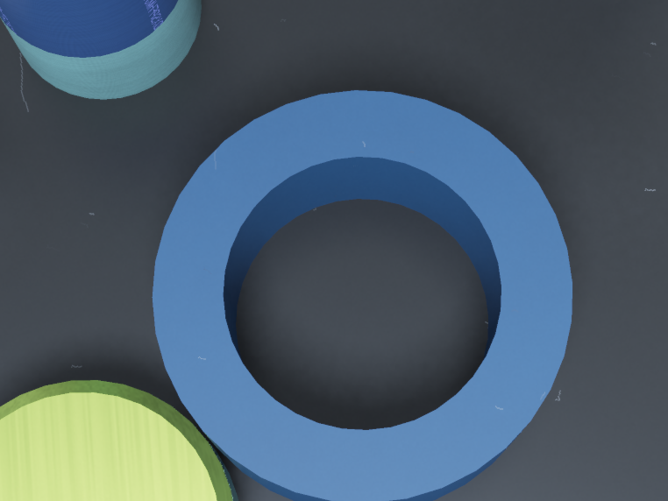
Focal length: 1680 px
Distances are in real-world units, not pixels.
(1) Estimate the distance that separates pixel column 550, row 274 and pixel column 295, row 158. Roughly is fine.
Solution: 0.08 m
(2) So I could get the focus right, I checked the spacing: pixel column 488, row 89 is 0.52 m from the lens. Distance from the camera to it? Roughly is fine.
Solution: 0.52 m
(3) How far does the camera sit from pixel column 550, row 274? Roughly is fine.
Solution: 0.46 m
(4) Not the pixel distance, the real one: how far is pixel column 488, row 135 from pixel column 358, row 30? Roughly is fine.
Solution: 0.08 m
